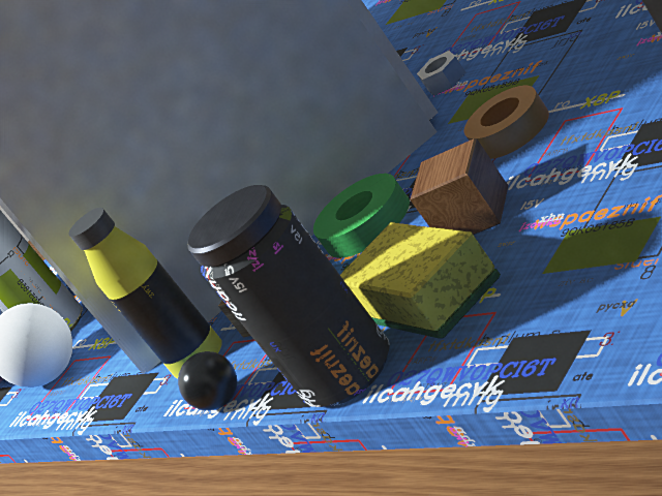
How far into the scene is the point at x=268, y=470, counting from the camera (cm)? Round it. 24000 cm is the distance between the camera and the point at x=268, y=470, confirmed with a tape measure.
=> It looks closer to 232 cm, so I'd double-check that 24000 cm.
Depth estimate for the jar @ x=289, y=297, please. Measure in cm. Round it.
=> Around 97 cm.
